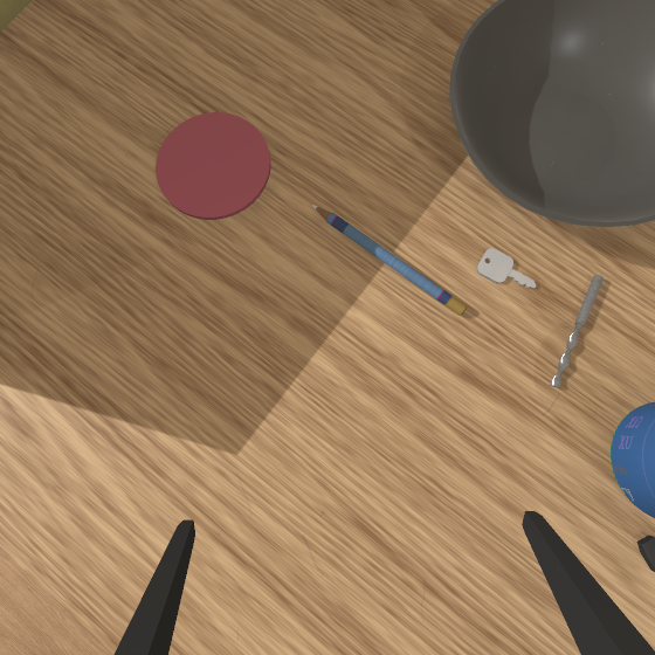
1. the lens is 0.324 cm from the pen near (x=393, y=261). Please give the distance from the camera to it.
That 0.324 cm doesn't fit this picture. I'd estimate 0.324 metres.
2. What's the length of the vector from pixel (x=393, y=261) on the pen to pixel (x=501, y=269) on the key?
0.075 metres.
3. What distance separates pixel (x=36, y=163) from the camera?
0.359 metres.
